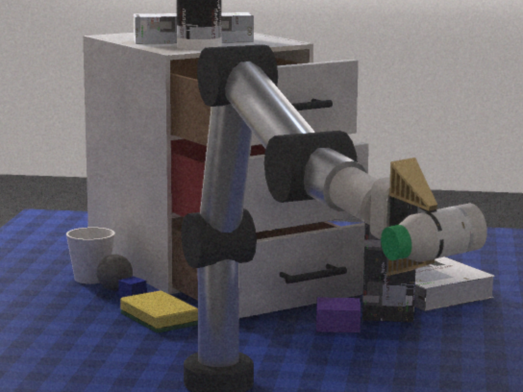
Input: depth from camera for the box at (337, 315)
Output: Roughly 198 centimeters.
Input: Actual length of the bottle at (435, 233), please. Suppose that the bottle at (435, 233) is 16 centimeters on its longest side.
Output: 16 centimeters.
